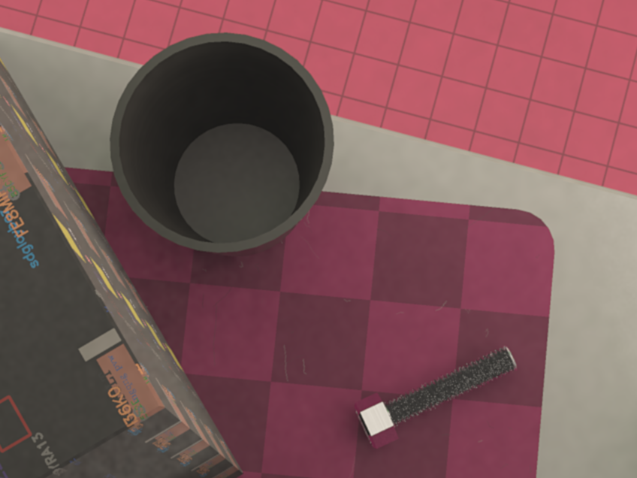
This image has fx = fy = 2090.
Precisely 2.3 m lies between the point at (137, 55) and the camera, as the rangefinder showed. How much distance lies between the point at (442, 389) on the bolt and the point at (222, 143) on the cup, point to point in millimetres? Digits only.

161

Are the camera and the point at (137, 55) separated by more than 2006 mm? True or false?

True.

